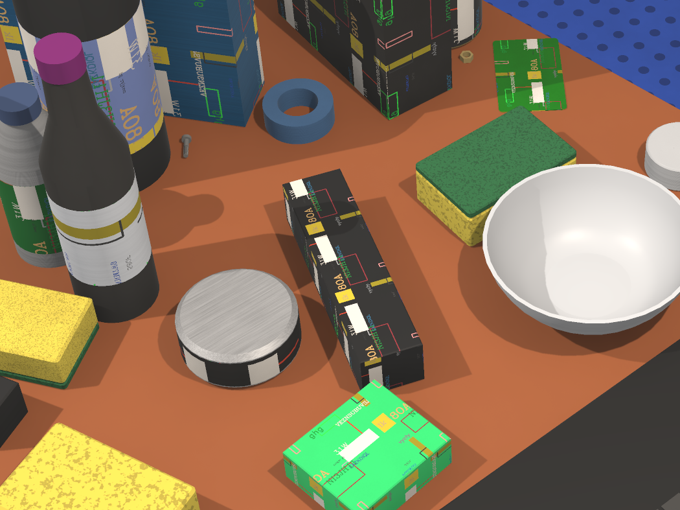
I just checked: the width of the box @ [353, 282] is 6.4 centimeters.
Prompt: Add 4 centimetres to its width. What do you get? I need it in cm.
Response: 10.4 centimetres.

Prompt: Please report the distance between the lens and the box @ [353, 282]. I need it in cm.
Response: 150.2 centimetres.

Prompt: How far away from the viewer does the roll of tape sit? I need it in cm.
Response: 167.2 centimetres.

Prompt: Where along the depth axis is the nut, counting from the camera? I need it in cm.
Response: 175.9 centimetres.

